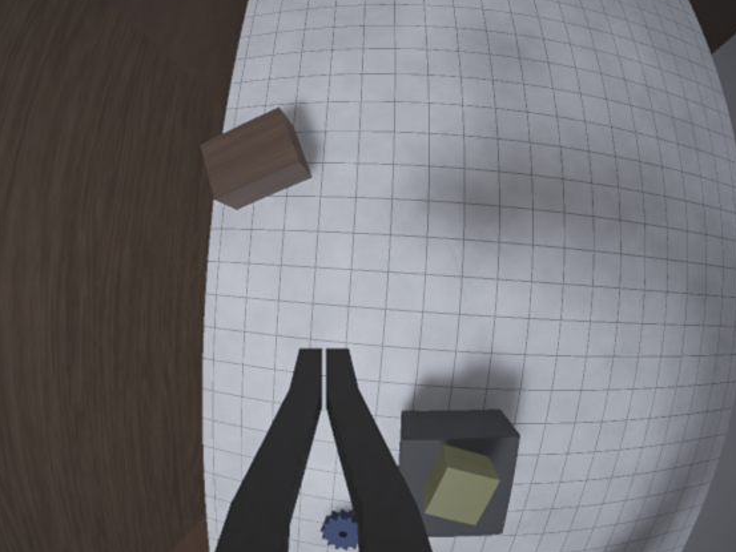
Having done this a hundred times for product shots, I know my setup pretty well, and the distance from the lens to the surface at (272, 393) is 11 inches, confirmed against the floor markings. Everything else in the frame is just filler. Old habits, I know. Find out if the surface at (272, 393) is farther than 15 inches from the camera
Nope
